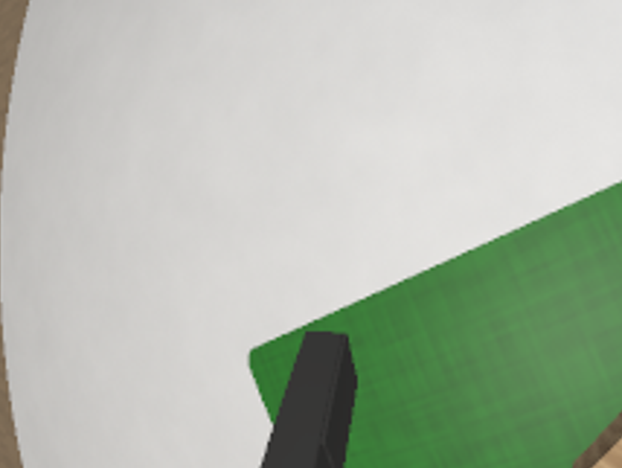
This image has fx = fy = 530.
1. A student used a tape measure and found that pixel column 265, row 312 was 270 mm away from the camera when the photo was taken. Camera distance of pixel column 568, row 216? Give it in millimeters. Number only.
188
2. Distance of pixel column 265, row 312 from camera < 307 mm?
yes
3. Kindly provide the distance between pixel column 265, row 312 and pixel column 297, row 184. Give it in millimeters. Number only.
66
